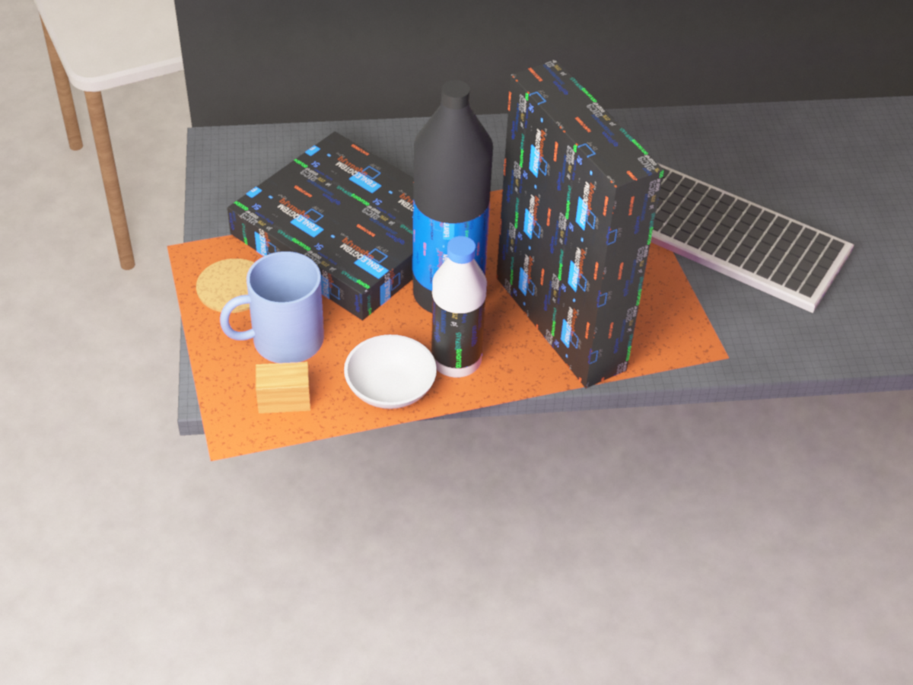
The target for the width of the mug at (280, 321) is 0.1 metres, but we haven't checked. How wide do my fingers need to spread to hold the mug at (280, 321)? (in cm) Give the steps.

Distance from the camera ~ 163.9 cm
Edge pixels: (247, 285), (323, 329)
Size in the image = sqrt((323 - 247)**2 + (329 - 285)**2) = 88 px
Focal length ~ 1420 px
True size = distance from the camera * size in the image / focal length = 163.9 * 88 / 1420 = 10.2 cm
